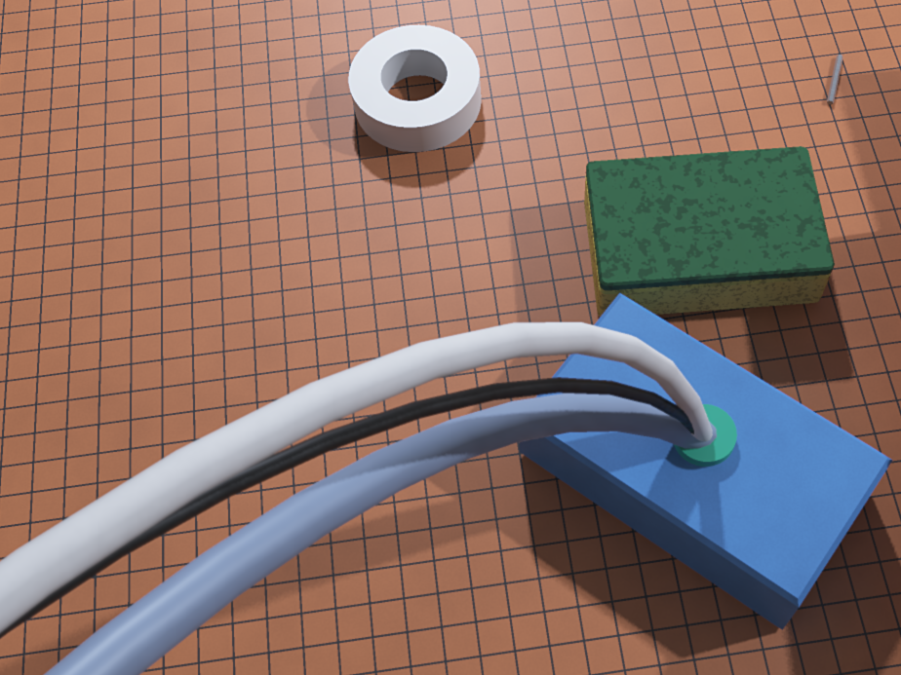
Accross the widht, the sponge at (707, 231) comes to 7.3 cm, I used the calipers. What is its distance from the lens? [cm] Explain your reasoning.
Real span ~ 7.3 cm, as given
Edges: (703, 153), (714, 309)
Apparent span = sqrt((714 - 703)**2 + (309 - 153)**2) = 156 px
Focal length ~ 1180 px
Depth = focal length * real span / apparent span = 1180 * 7.3 / 156 = 55.2 cm
